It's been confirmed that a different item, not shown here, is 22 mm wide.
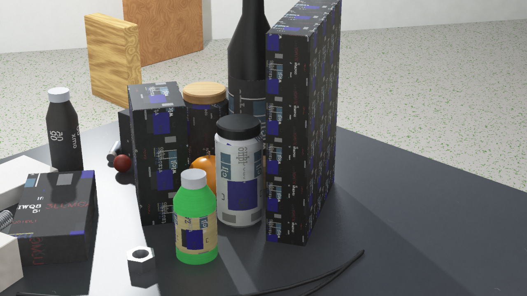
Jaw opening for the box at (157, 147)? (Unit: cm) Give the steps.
Distance ~ 95.1 cm
Endpoints: (133, 155), (187, 151)
Span in pixels = sqrt((187 - 133)**2 + (155 - 151)**2) = 54 px
Focal length ~ 750 px
Actual span = distance * span in pixels / focal length = 95.1 * 54 / 750 = 6.8 cm
